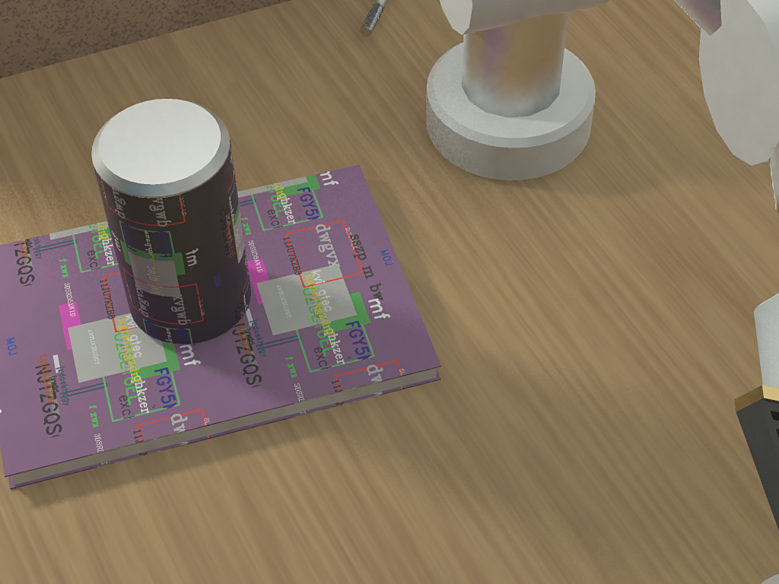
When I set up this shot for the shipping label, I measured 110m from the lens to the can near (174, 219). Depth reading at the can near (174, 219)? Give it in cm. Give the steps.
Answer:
110m can't be right, so I'll go by the picture.
Physical size ~ 6.4 cm
Endpoints: (111, 237), (239, 205)
Apparent size = sqrt((239 - 111)**2 + (237 - 205)**2) = 132 px
Focal length ~ 1380 px
Distance = focal length * physical size / apparent size = 1380 * 6.4 / 132 = 66.9 cm
